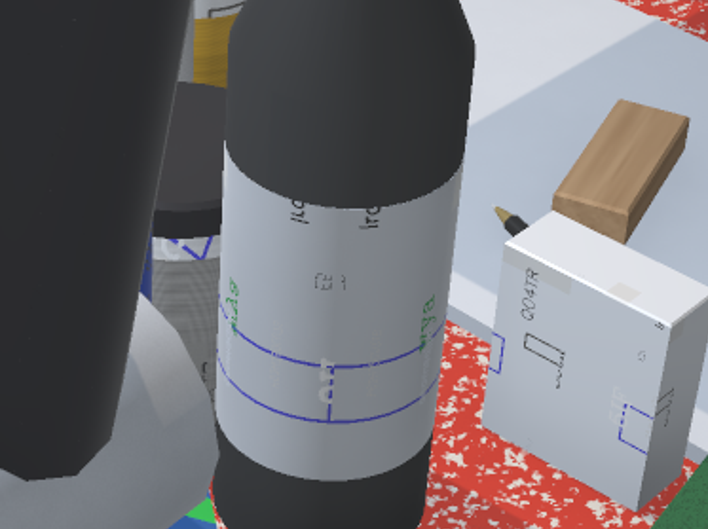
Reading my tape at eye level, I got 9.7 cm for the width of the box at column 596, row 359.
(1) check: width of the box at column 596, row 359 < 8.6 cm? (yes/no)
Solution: No
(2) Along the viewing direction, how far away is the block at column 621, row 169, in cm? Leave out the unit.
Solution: 119.5
